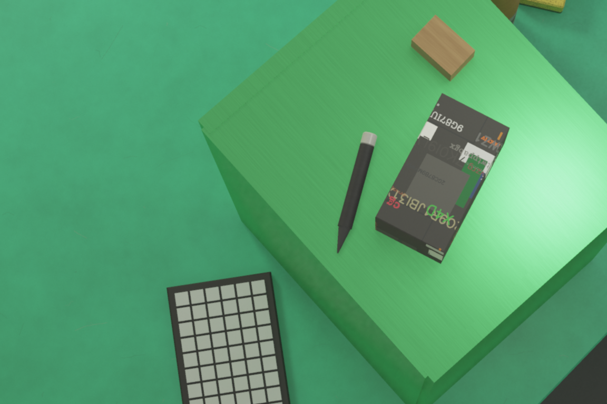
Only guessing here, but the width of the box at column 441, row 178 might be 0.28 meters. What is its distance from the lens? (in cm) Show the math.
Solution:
Real span ≈ 7.2 cm
Edges: (406, 159), (476, 196)
Span in pixels = sqrt((476 - 406)^2 + (196 - 159)^2) = 79 px
Focal length ≈ 1830 px
Depth = focal length * real span / span in pixels = 1830 * 7.2 / 79 = 166.8 cm
